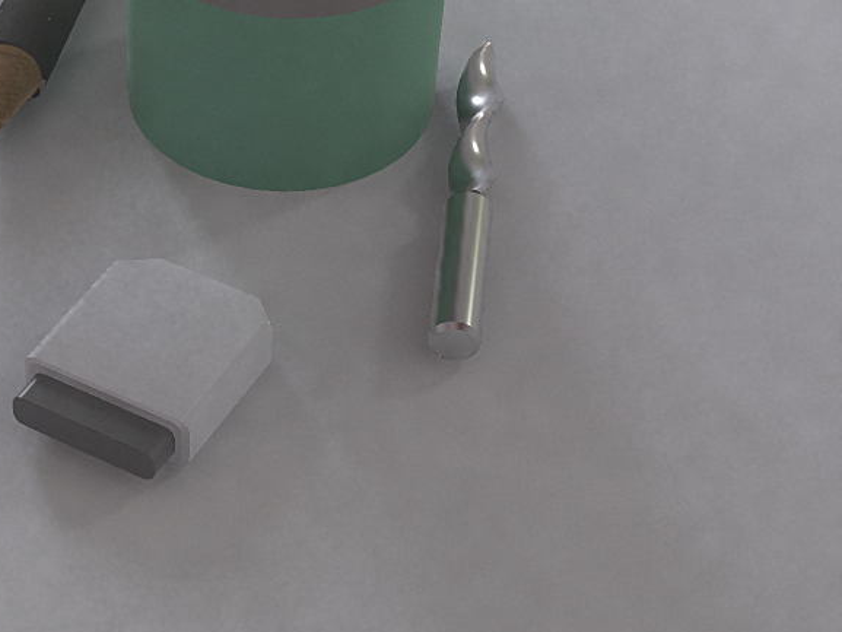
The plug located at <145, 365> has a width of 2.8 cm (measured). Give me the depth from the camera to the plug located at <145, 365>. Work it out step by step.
Physical span = 2.8 cm (as stated)
Opposite edges: (73, 307), (218, 425)
Span in pixels = √((218 − 73)² + (425 − 307)²) = 187 px
Focal length ≈ 2430 px
Depth = focal length × physical span / span in pixels = 2430 × 2.8 / 187 = 36.4 cm
